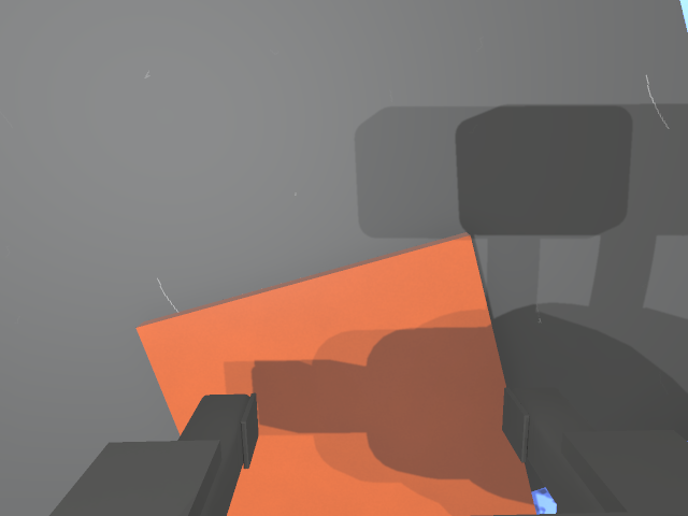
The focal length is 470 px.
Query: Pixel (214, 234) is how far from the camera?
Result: 0.15 m
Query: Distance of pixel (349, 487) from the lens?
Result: 0.163 m
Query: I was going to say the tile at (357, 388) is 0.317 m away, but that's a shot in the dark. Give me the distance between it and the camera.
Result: 0.155 m
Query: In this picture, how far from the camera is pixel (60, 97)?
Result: 0.142 m
